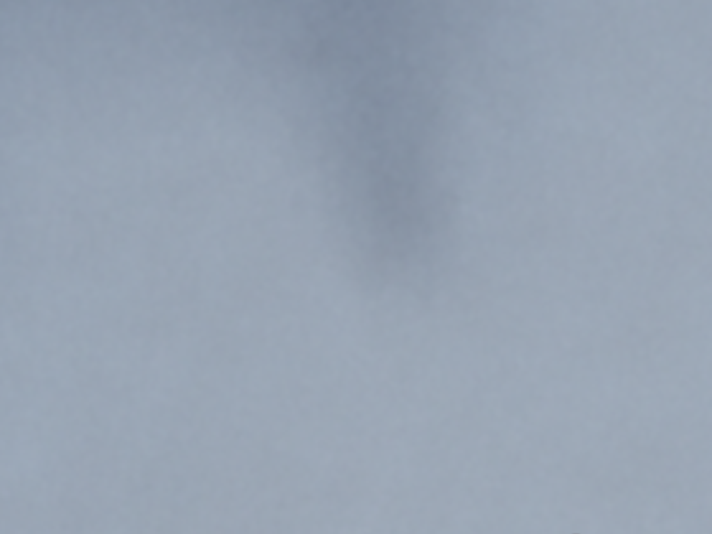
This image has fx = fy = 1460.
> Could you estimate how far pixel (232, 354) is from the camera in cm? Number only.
18.8
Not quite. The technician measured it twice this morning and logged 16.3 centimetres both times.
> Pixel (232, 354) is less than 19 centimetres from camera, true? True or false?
true
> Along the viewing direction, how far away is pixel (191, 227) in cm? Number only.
15.8
